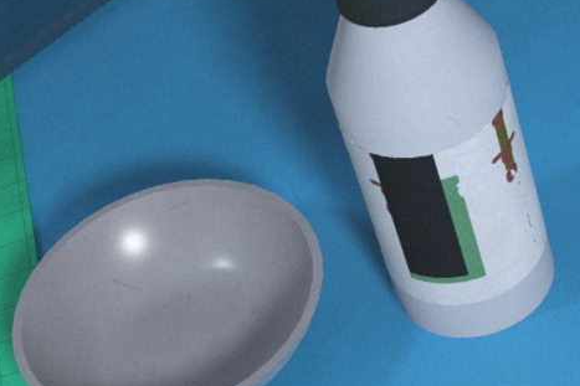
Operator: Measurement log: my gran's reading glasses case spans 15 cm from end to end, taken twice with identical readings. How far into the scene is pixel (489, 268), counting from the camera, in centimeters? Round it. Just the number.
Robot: 60
